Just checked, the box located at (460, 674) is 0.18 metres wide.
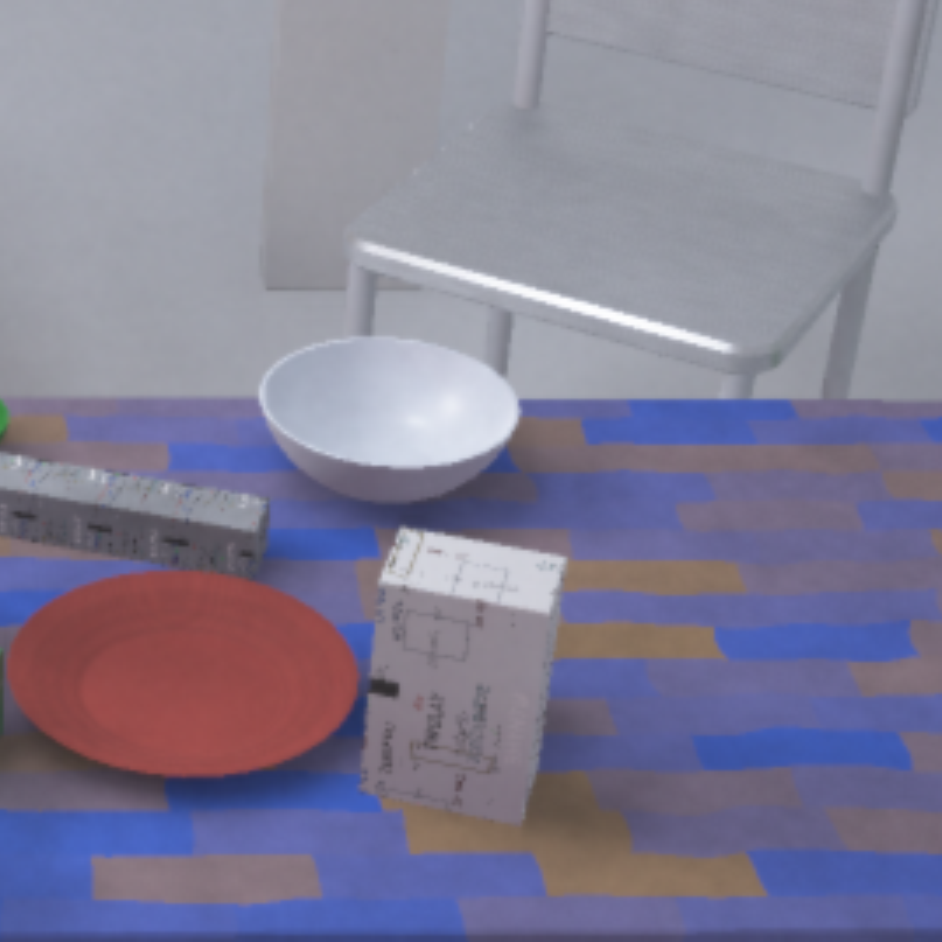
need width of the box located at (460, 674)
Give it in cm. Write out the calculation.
True size = 18.0 cm, as given
Answer: 18.0 cm
